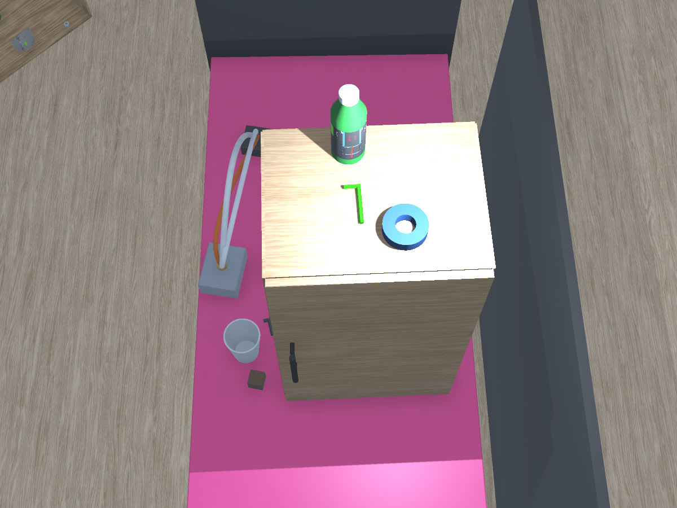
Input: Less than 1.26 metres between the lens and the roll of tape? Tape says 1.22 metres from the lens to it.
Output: yes
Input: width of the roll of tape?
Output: approximately 0.06 metres
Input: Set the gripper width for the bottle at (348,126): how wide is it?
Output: approximately 0.05 metres
